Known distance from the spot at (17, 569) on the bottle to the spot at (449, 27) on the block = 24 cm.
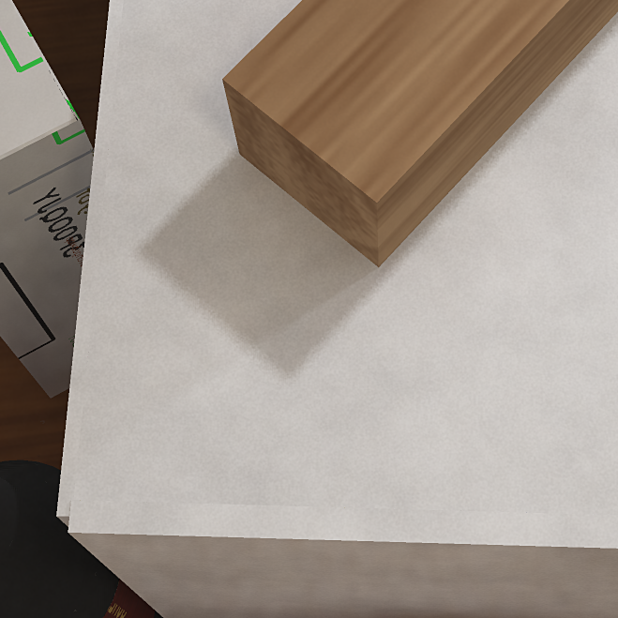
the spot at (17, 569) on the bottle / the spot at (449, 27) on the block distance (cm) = 24
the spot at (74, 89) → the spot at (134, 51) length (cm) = 31
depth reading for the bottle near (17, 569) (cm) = 52
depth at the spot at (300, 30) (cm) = 46
